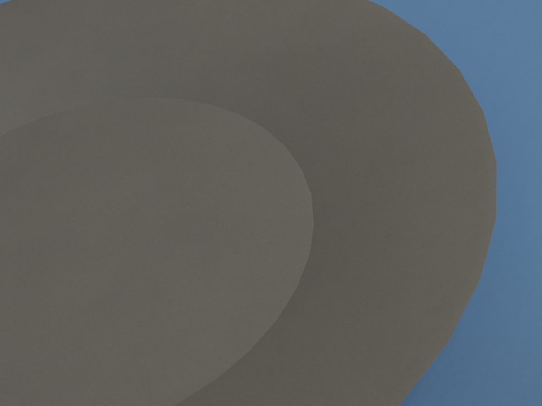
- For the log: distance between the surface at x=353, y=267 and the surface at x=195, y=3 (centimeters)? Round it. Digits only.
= 12
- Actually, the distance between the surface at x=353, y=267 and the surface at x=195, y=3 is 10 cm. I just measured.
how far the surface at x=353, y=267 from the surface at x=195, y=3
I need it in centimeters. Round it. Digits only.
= 10
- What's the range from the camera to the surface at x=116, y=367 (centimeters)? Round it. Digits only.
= 24
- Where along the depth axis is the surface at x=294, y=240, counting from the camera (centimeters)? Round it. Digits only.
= 26
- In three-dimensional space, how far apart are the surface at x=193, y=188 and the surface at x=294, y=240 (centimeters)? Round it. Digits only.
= 3
